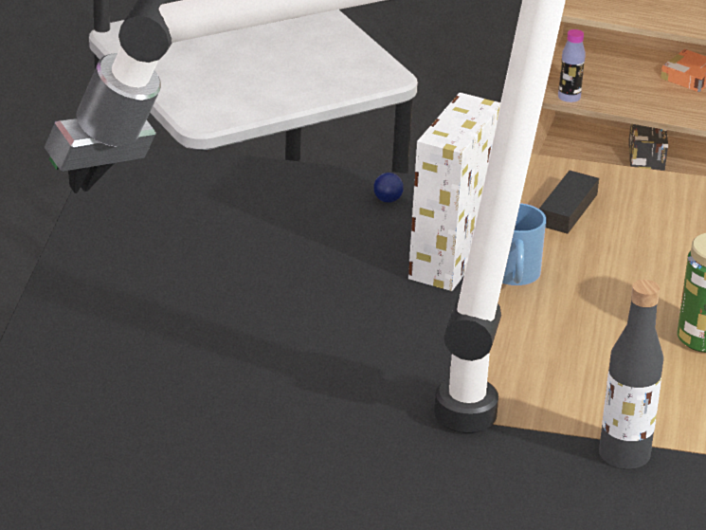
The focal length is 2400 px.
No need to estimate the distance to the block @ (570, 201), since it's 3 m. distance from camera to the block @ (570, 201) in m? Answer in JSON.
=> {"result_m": 3}
